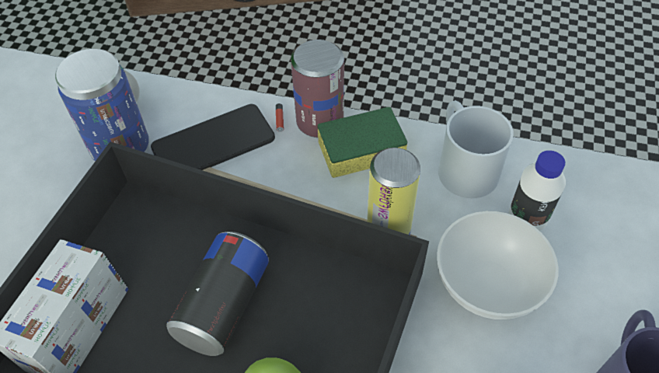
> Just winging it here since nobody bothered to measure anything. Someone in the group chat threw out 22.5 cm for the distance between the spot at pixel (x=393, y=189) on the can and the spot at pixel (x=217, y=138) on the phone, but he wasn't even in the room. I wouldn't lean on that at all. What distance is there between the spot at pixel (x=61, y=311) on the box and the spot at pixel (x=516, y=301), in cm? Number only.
48.2
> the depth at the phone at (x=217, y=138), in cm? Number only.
87.2
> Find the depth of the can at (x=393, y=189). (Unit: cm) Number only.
66.9
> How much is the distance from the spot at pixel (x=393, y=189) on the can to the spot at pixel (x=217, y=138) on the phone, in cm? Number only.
30.5
